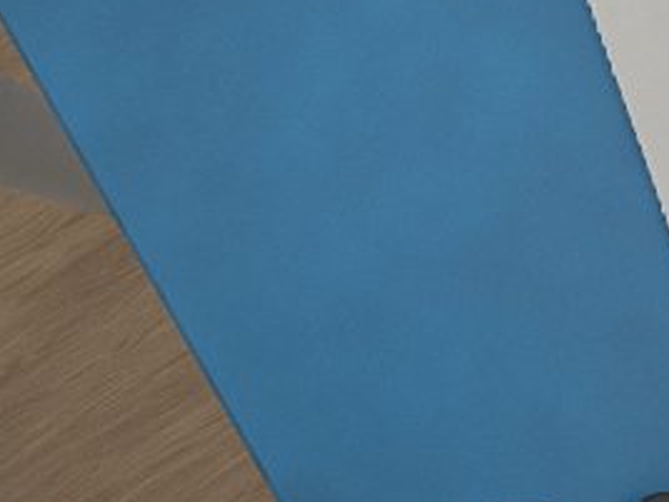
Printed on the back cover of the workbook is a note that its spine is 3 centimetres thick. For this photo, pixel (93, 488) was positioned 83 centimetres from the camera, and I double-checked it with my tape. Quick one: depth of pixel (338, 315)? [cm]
14 centimeters.
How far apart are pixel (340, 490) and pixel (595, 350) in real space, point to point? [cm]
5.1 centimeters.
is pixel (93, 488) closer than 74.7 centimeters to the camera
No.
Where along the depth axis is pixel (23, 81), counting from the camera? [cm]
86.1 centimeters.
